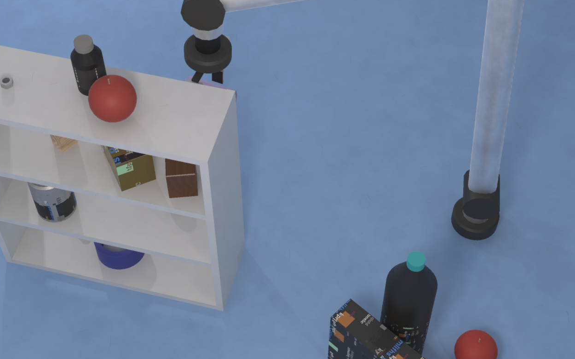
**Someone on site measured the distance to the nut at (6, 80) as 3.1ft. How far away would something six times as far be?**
Going by the figure you gave, it's 18.6ft.

